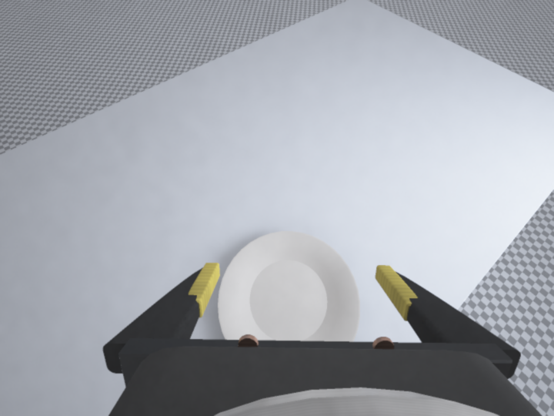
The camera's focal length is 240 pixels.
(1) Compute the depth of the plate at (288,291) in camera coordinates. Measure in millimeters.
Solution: 372
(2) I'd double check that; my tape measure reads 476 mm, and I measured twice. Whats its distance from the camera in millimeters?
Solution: 476
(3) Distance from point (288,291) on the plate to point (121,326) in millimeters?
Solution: 326
